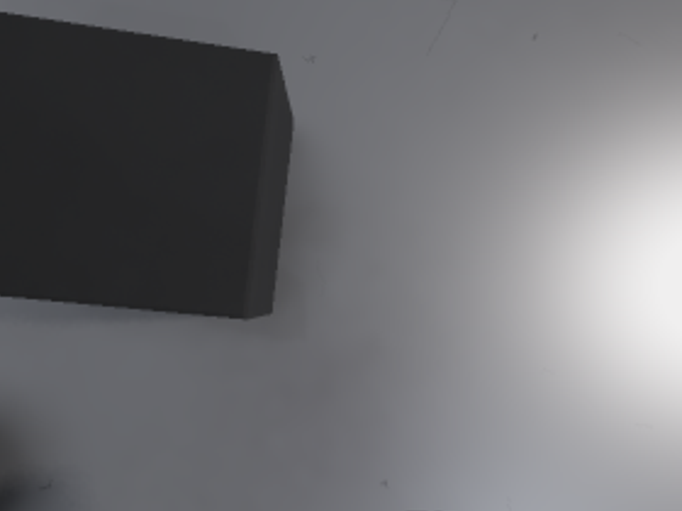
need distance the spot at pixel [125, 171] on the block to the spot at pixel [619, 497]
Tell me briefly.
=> They're about 0.155 meters apart.
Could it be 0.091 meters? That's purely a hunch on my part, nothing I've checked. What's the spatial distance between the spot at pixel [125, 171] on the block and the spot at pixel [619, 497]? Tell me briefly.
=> It comes to 0.155 meters.
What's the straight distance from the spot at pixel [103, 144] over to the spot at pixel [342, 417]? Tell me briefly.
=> It's about 0.093 meters.
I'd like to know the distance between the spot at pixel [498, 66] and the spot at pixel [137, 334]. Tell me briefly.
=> Looks like 0.123 meters.
